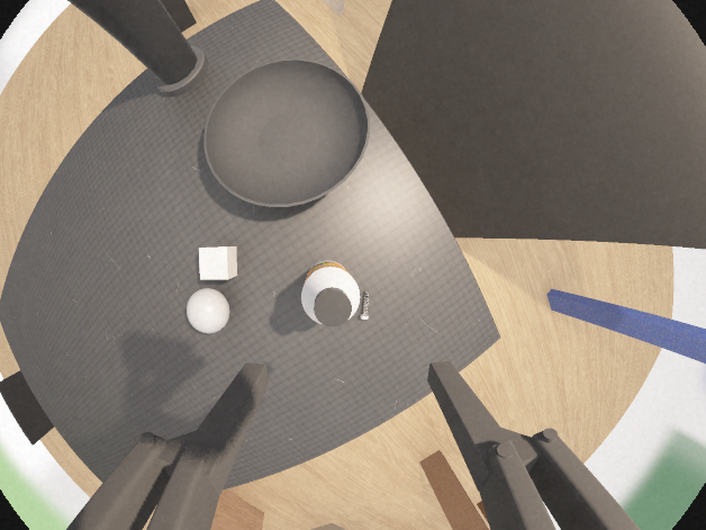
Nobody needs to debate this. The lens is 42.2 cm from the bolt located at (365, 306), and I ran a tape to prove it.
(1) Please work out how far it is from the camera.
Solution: 42.2 cm
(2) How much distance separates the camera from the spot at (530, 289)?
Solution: 166.6 cm
